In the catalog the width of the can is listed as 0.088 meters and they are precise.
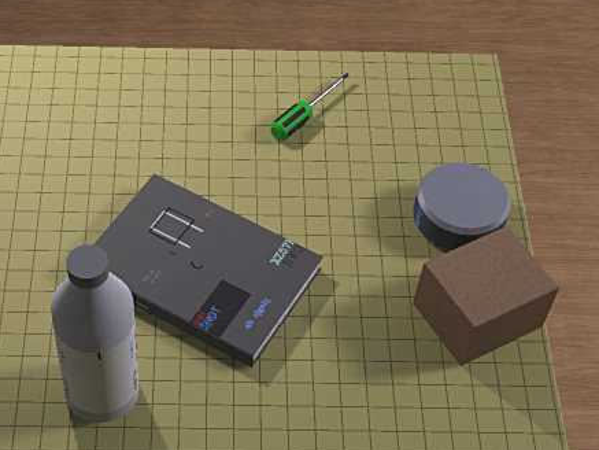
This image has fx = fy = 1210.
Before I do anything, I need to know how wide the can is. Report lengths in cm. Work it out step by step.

Actual size = 8.8 cm, as given
So the width is 8.8 cm.
